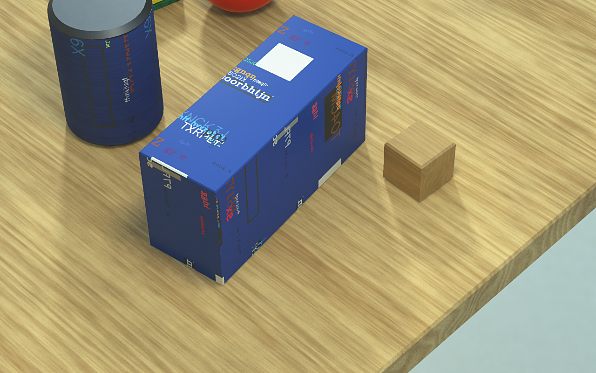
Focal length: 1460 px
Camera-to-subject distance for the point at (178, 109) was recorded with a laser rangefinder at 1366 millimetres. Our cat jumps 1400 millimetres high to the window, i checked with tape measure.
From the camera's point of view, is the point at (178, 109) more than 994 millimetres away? Yes.
